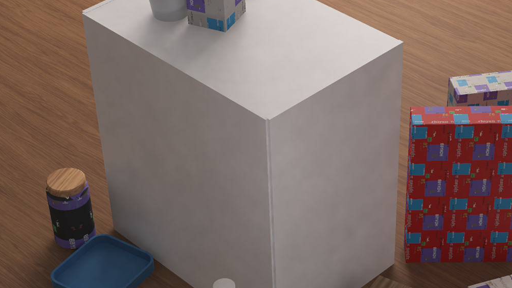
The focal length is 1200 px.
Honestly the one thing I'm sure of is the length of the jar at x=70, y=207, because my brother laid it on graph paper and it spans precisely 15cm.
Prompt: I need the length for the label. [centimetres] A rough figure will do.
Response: 15cm.

